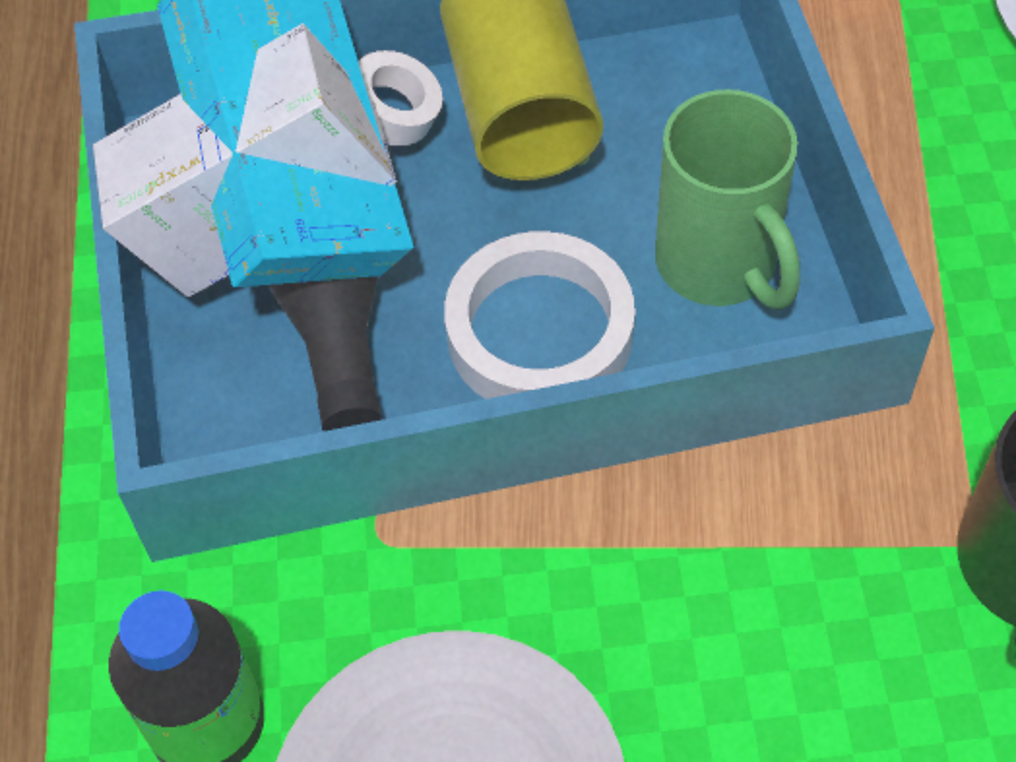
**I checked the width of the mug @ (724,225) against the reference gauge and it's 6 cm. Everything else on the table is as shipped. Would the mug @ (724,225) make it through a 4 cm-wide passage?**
No.

